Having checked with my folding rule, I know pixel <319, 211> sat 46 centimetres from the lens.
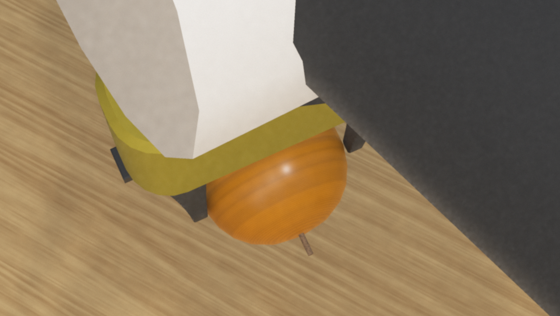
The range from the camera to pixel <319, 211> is 46 centimetres.
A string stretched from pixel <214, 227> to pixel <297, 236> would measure 15.3 centimetres.
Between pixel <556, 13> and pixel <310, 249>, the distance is 32.1 centimetres.
